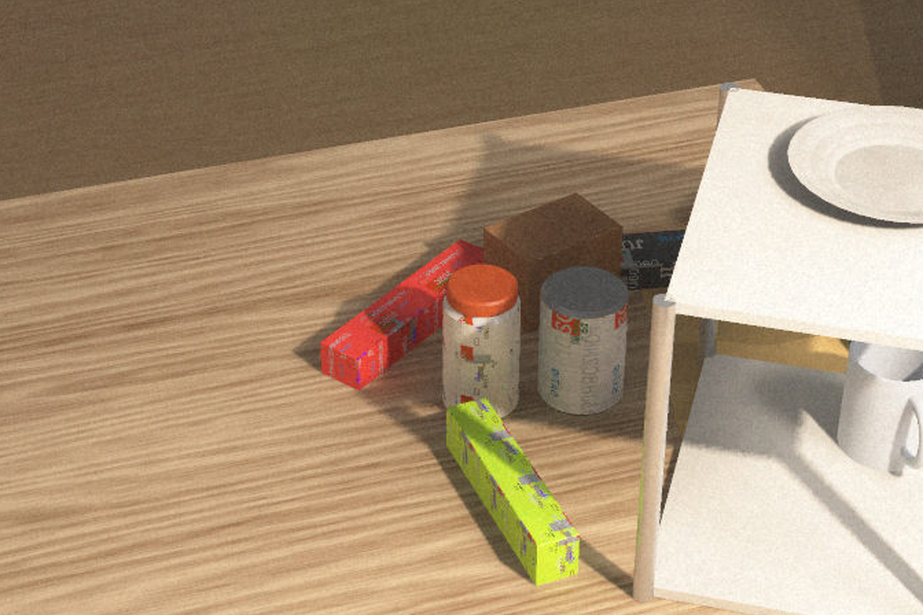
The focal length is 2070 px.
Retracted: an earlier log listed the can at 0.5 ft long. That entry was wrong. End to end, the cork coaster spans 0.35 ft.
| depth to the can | 5.7 ft |
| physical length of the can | 0.4 ft |
